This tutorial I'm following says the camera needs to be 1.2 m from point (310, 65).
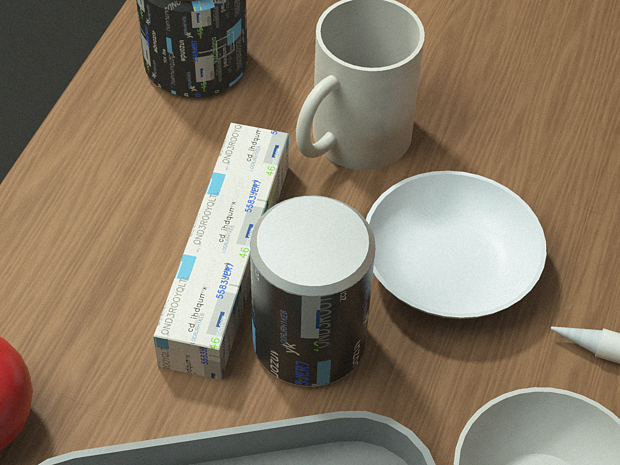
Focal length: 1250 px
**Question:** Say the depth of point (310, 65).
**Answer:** 0.975 m

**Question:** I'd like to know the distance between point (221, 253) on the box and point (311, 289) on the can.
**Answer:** 0.119 m

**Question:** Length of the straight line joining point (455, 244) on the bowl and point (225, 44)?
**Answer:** 0.224 m

